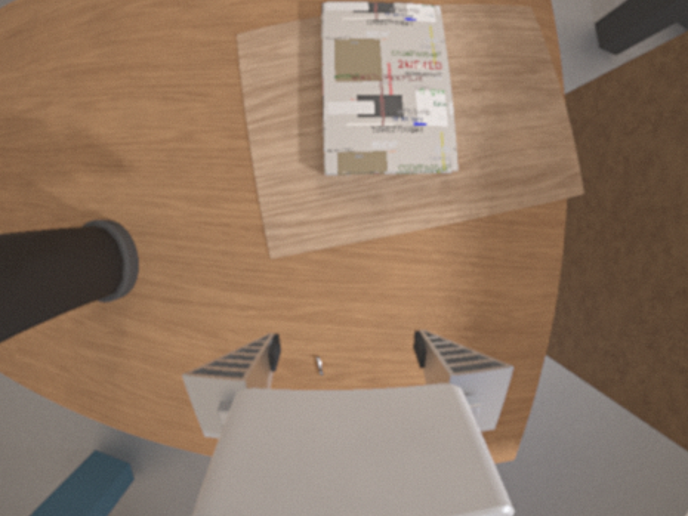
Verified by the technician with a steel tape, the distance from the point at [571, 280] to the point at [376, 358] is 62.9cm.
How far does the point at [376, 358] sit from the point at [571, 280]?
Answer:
62.9cm.
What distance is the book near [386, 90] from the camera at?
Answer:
Approx. 29.5cm.
